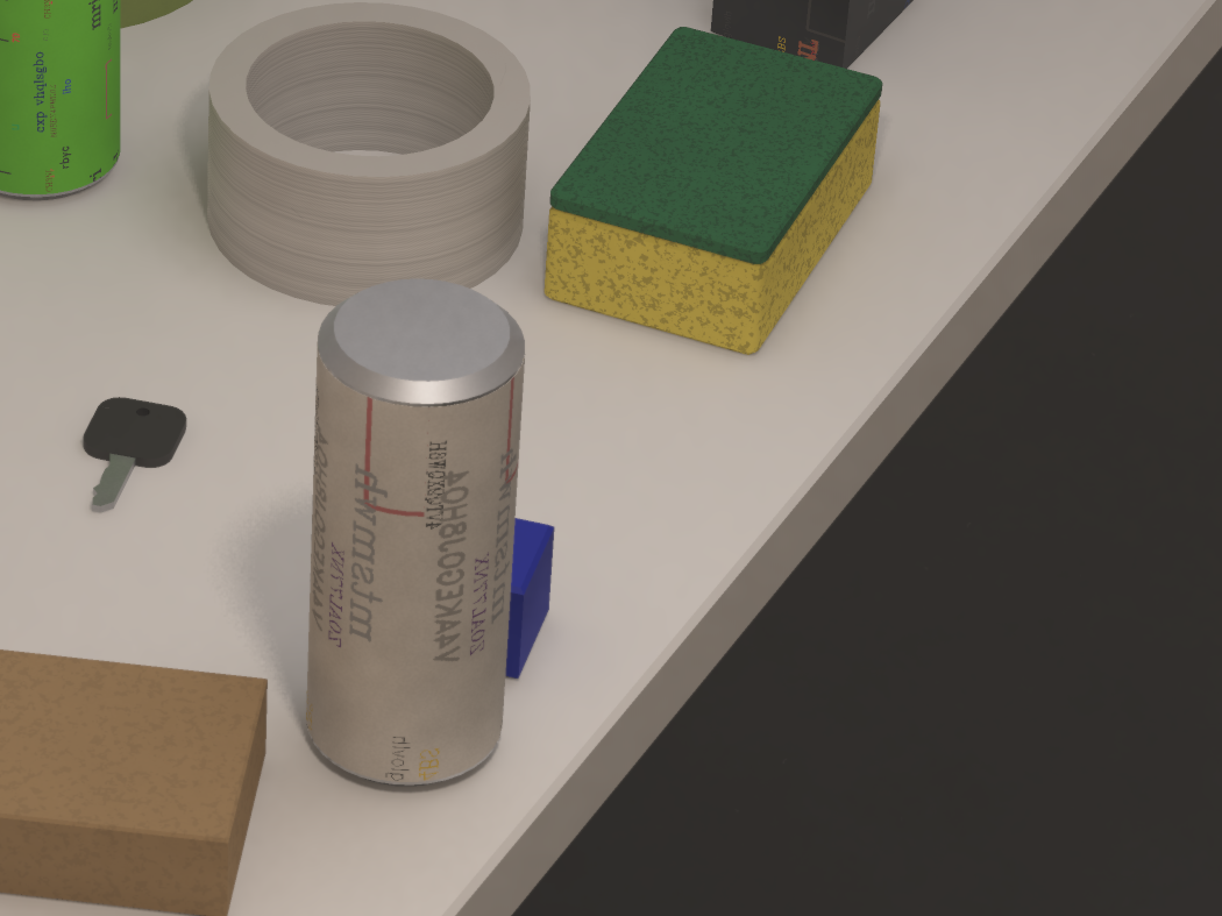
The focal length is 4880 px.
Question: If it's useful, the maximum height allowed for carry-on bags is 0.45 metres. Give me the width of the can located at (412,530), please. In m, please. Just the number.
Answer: 0.05

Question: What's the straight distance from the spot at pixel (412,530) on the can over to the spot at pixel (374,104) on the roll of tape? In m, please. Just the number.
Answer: 0.32

